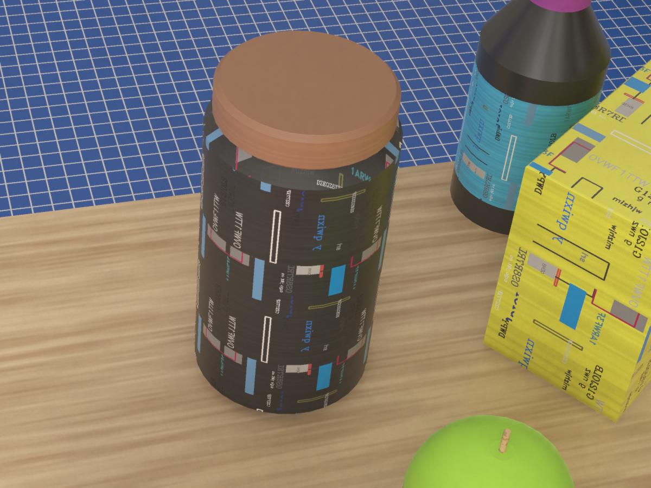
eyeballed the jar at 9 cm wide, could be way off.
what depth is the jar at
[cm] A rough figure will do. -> roughly 48 cm
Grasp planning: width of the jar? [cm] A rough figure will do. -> roughly 7 cm
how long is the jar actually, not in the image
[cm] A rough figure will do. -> roughly 15 cm
